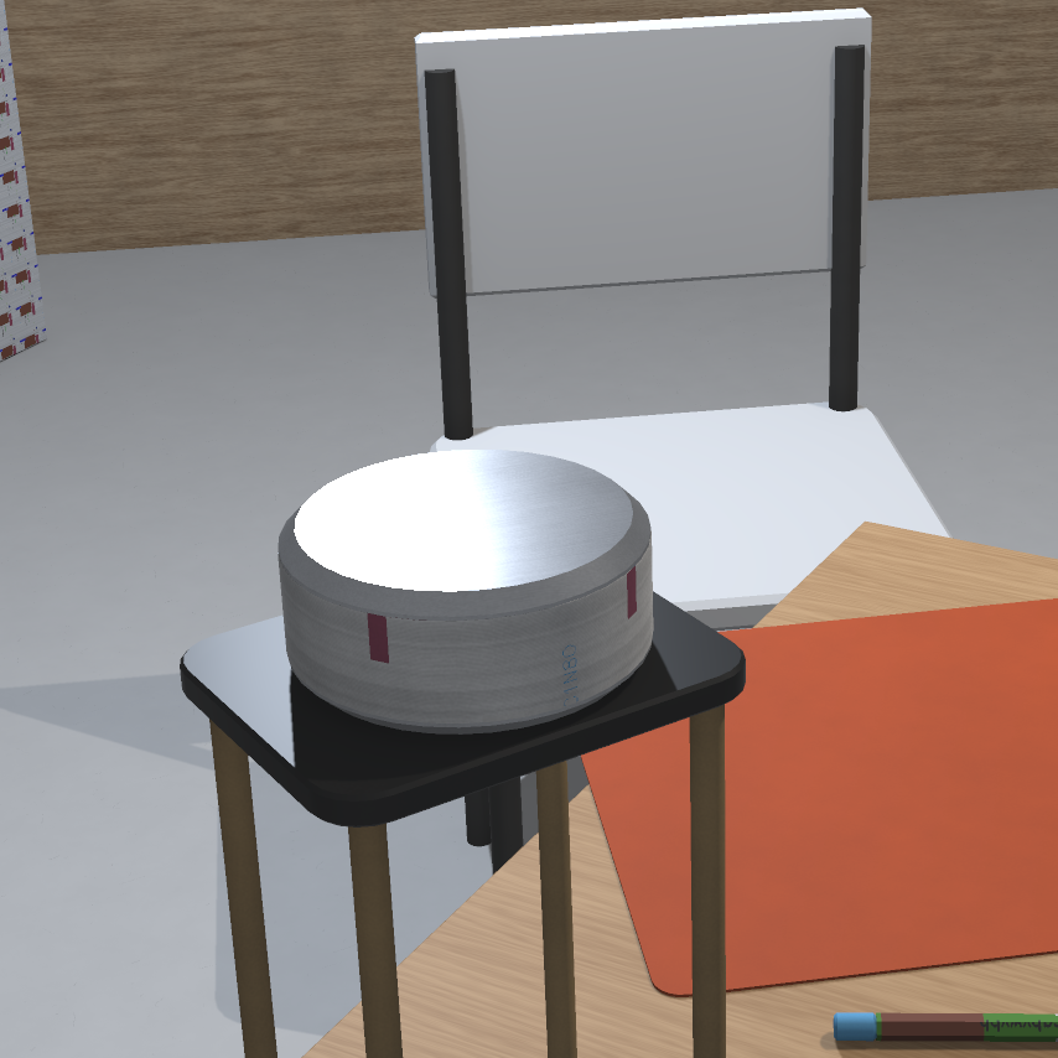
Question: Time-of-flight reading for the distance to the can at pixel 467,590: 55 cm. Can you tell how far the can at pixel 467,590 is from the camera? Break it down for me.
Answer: Depth: about 55.0 cm (from the question)
Answer: 55.0 cm
